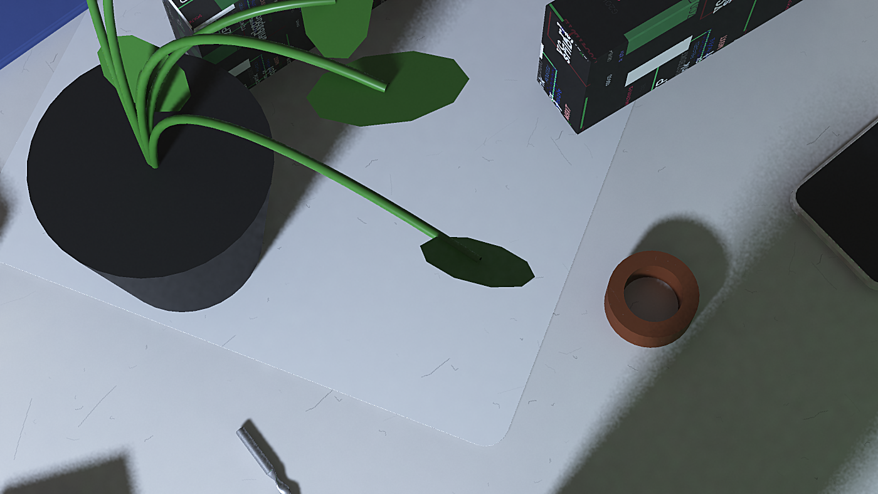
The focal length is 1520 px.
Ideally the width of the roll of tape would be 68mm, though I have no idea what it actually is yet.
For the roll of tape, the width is 49mm.
